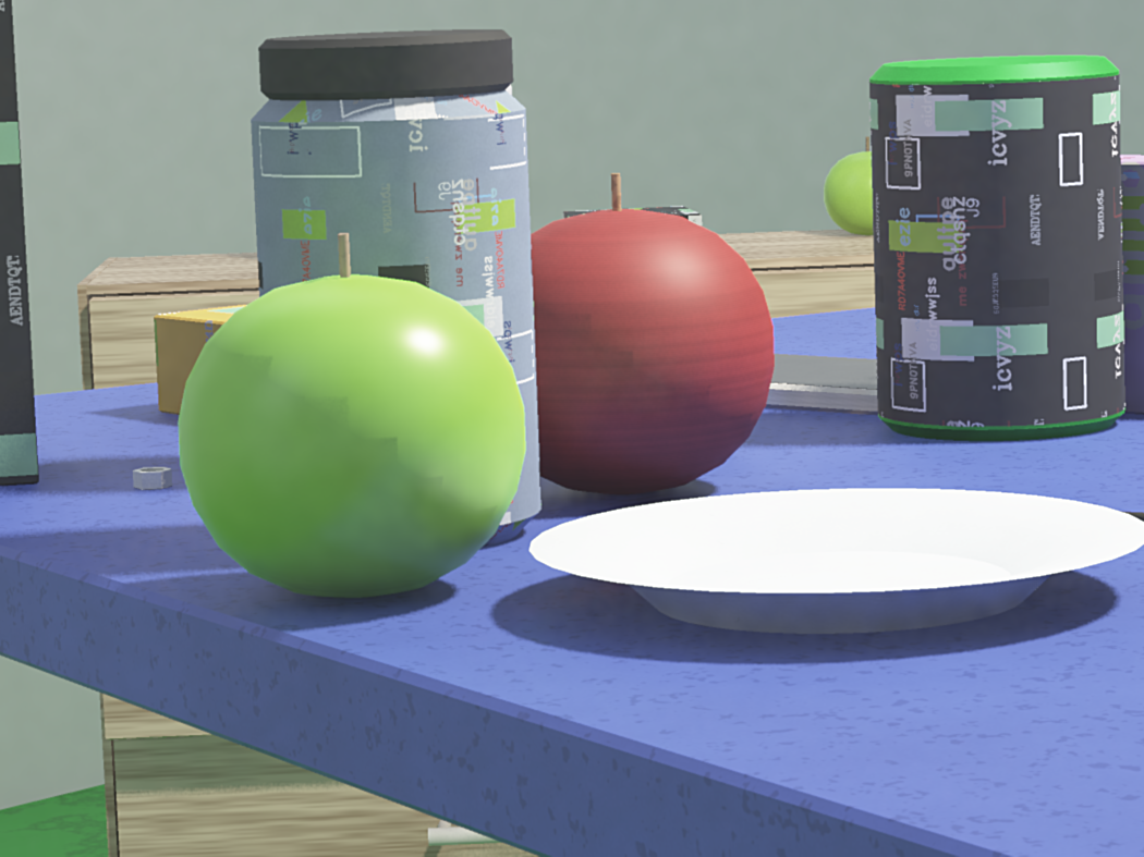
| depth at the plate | 85.8 centimetres |
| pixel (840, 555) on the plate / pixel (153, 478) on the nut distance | 25.2 centimetres |
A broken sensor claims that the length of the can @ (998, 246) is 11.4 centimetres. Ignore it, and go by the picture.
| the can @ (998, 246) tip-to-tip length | 11.2 centimetres |
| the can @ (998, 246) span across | 7.3 centimetres |
